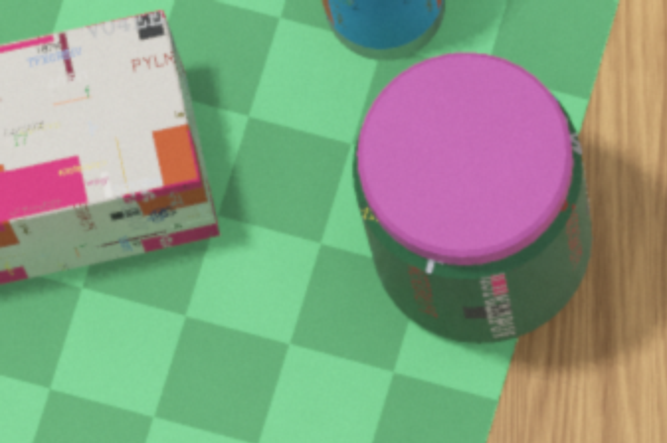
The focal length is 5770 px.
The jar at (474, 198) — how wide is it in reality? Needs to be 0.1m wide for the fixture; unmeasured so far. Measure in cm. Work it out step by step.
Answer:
Depth: about 213.0 cm
Opposite edges: (365, 224), (582, 170)
Size in pixels = sqrt((582 - 365)^2 + (224 - 170)^2) = 224 px
Real size = depth * size in pixels / focal length = 213.0 * 224 / 5770 = 8.3 cm
